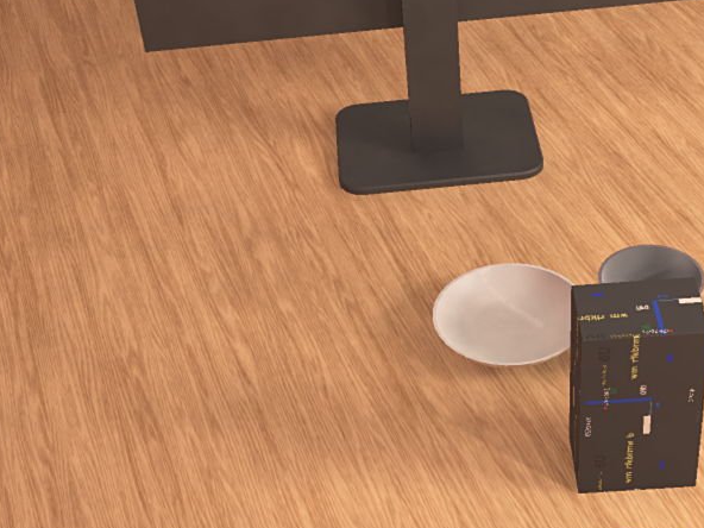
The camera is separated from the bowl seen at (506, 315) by 1250 mm.
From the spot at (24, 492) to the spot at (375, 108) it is 623 mm.
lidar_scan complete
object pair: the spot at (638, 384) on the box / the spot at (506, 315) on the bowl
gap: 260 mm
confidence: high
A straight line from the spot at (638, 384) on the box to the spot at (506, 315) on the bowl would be 260 mm long.
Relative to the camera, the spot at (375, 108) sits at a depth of 1531 mm.
